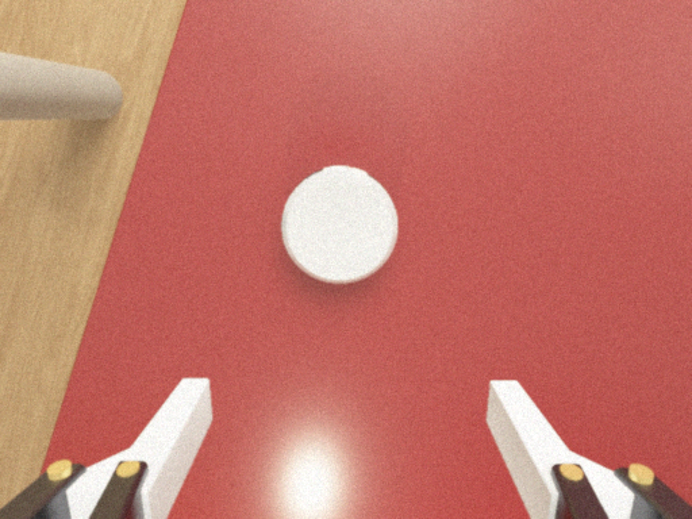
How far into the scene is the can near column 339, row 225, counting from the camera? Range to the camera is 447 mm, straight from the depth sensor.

447 mm.

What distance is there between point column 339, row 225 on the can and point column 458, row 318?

180 mm.

